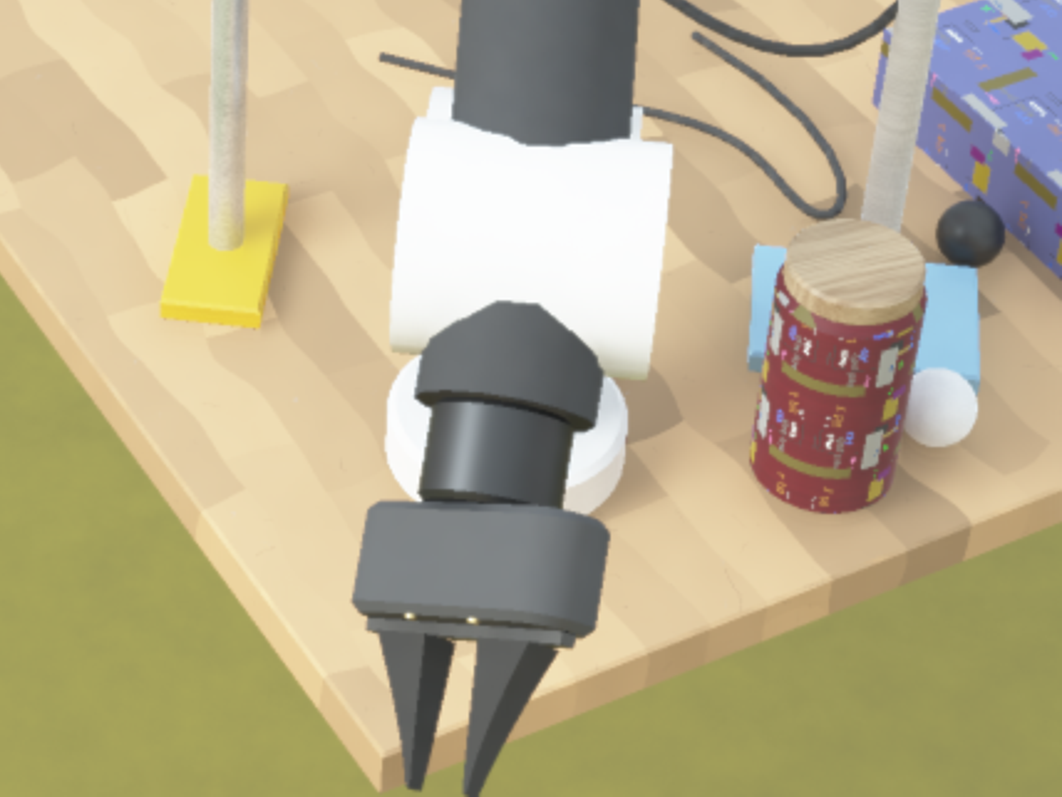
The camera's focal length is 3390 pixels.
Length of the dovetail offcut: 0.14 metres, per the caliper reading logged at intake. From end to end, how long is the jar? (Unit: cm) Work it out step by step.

Distance from the camera ≈ 178.1 cm
Endpoints: (810, 511), (864, 223)
Apparent span = √((864 − 810)² + (511 − 223)²) = 293 px
Physical span = distance from the camera × apparent span / focal length = 178.1 × 293 / 3390 = 15.4 cm
